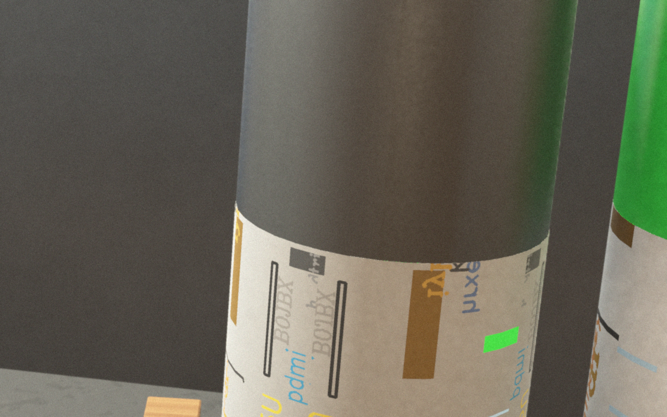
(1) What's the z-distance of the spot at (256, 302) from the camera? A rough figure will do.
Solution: It's roughly 43 centimeters from the lens.
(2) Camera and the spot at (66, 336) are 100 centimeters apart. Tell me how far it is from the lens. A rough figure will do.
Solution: You said it's 100 centimeters.
